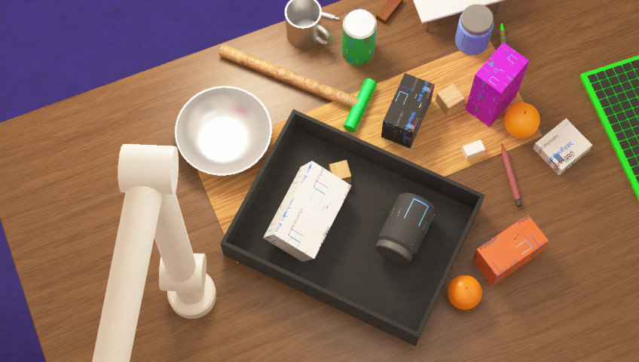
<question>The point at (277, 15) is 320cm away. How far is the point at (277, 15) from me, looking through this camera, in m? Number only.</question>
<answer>3.2</answer>
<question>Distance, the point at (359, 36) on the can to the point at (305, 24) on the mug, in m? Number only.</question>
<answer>0.18</answer>
